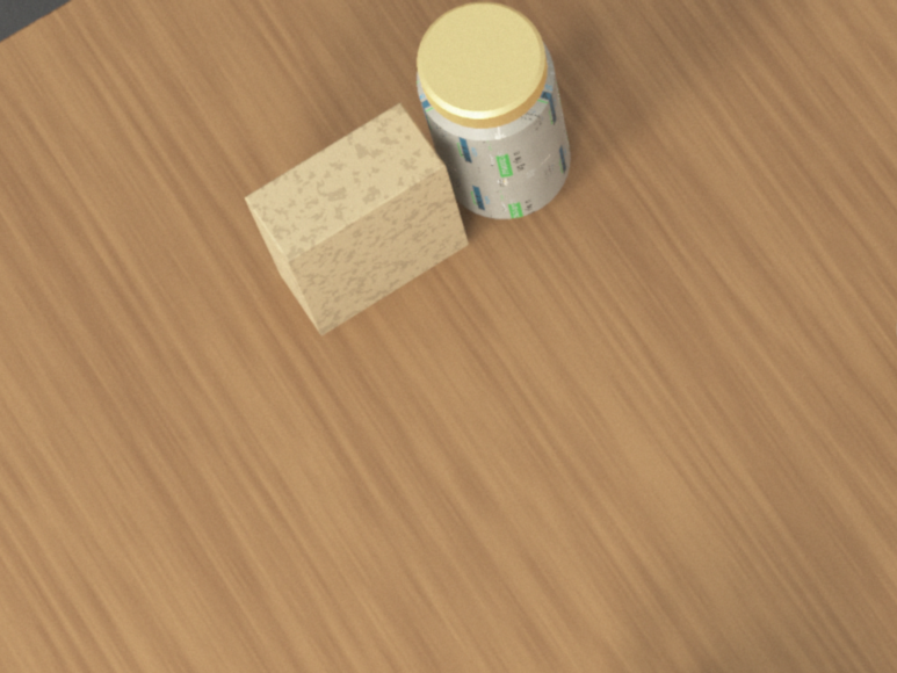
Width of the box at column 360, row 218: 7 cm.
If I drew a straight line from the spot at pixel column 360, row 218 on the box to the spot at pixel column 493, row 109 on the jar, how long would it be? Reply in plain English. A string stretched from the spot at pixel column 360, row 218 on the box to the spot at pixel column 493, row 109 on the jar would measure 6 cm.
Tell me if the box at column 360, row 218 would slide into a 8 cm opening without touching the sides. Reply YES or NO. YES
